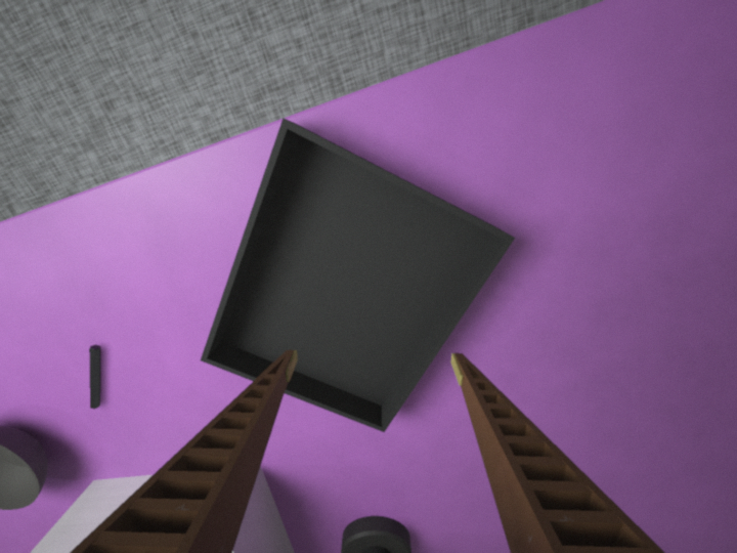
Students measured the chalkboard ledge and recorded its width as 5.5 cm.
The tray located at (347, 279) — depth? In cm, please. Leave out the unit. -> 27.8
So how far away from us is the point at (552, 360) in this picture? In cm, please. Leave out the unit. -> 30.6
